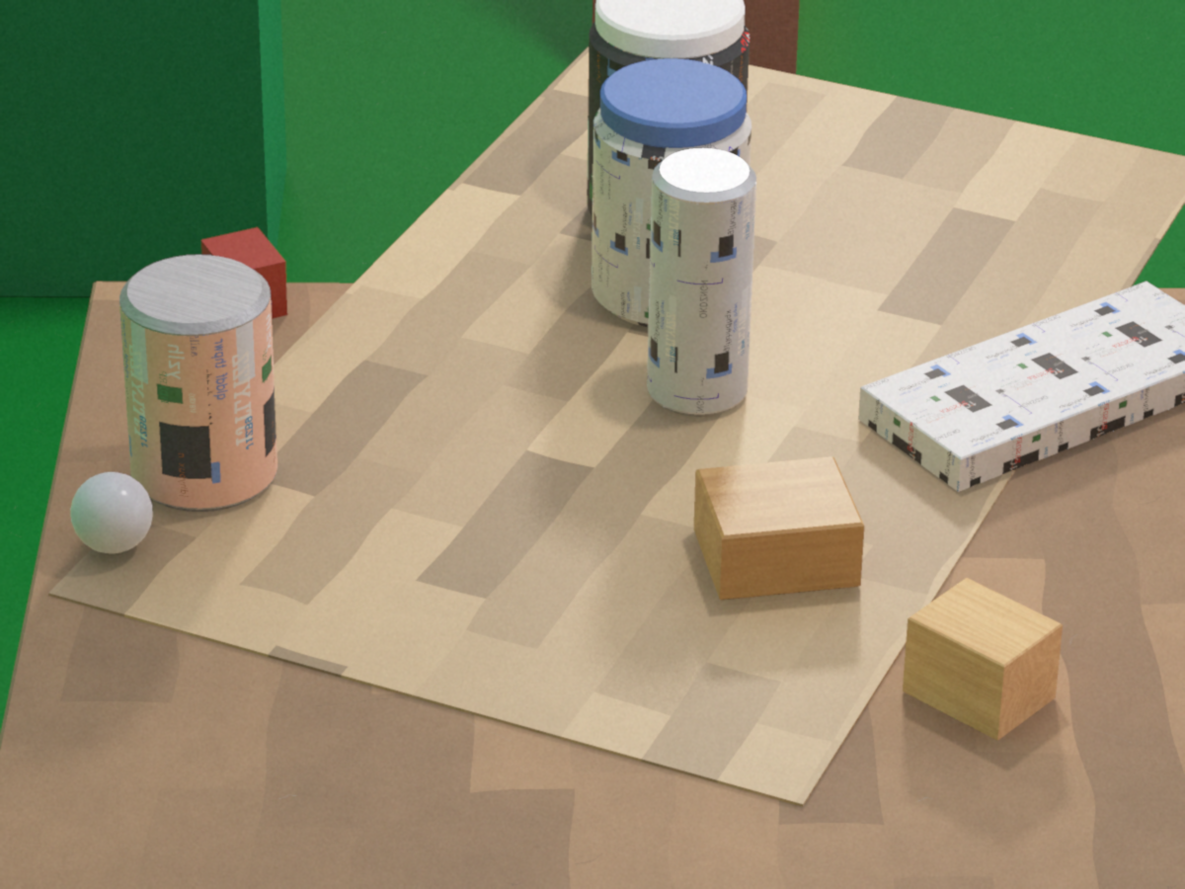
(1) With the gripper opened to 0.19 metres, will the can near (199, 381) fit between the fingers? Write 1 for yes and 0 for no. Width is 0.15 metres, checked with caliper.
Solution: 1
